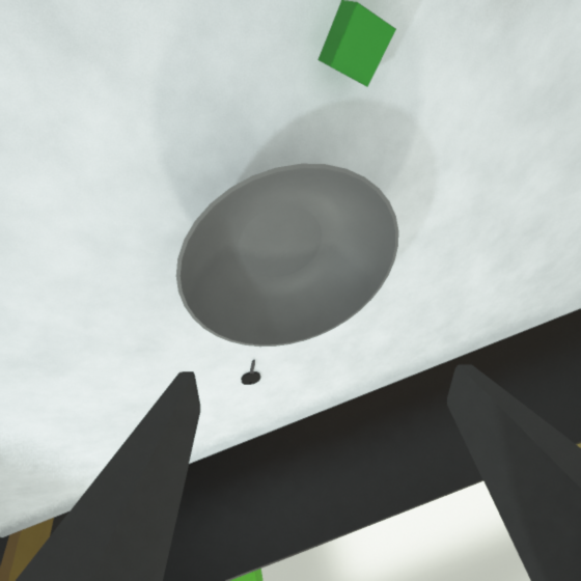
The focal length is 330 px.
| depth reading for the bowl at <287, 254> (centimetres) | 31.9 |
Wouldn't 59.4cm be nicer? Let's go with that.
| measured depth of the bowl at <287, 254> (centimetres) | 31.9 |
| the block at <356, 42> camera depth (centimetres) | 19.6 |
